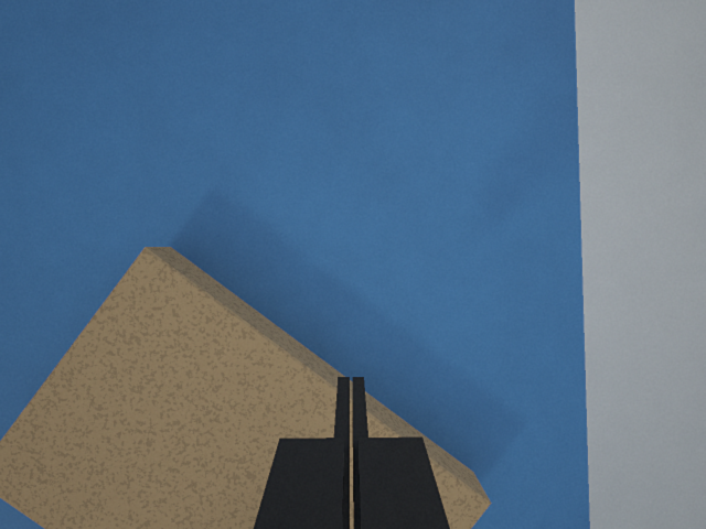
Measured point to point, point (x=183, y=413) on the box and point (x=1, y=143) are 13.9 cm apart.
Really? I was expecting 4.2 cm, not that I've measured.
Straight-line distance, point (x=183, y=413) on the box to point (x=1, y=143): 13.9 cm.
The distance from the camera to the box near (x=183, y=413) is 13.8 cm.
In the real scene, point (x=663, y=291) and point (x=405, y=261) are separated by 115 cm, point to point.
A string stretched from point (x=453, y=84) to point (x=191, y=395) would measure 16.7 cm.
